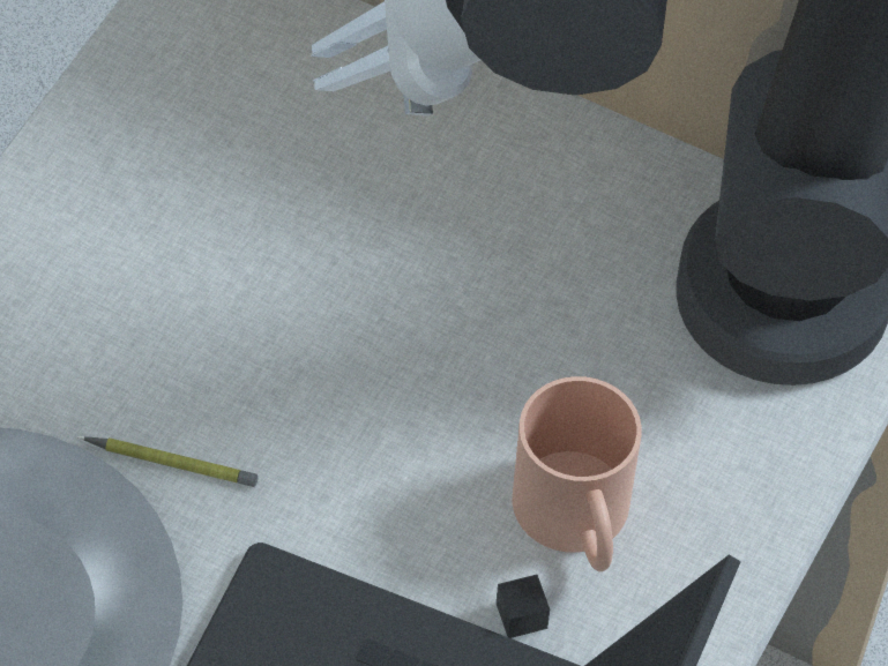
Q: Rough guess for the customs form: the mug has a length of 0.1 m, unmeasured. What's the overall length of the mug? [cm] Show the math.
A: Distance: about 191.8 cm
Edges: (560, 550), (588, 377)
Size in the image = sqrt((588 - 560)^2 + (550 - 377)^2) = 175 px
Focal length: about 3080 px
Actual size = distance * size in the image / focal length = 191.8 * 175 / 3080 = 10.9 cm
